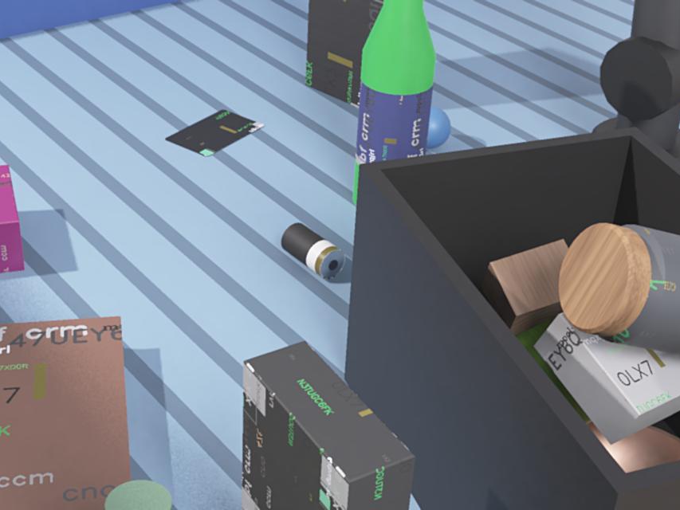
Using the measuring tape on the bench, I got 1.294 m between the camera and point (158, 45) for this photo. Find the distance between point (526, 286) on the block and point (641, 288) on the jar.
Approximately 0.108 m.
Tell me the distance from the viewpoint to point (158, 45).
1.294 m.
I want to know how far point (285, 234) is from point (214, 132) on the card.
Approximately 0.224 m.
